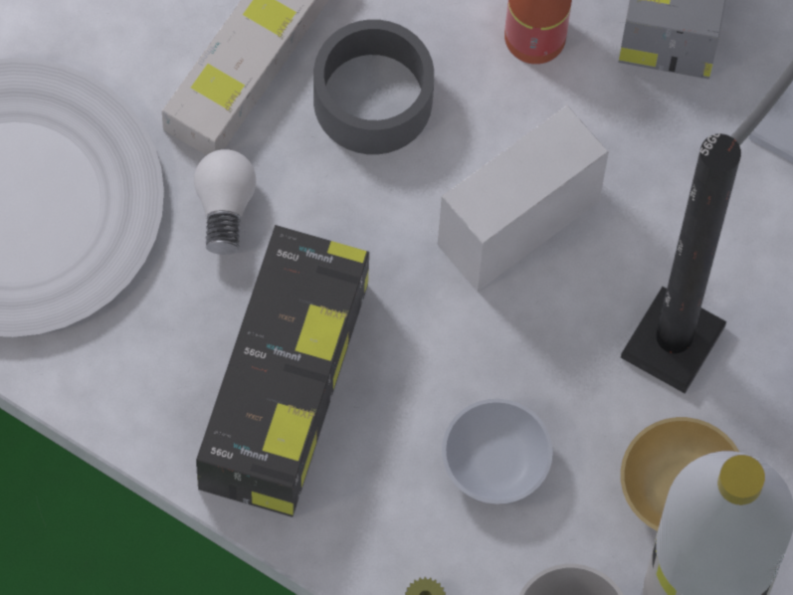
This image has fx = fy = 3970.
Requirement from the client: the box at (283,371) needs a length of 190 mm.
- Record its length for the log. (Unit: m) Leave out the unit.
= 0.2
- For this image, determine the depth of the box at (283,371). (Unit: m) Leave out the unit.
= 2.89
